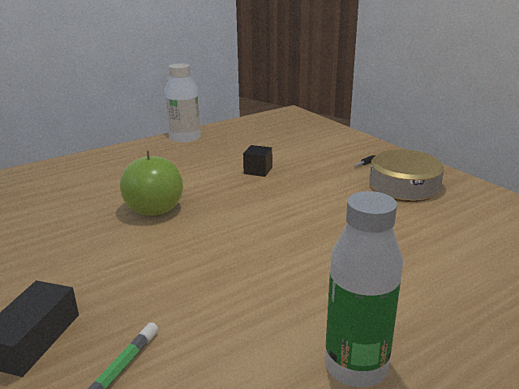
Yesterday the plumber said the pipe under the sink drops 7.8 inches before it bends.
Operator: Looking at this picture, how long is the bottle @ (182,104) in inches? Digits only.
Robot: 4.5
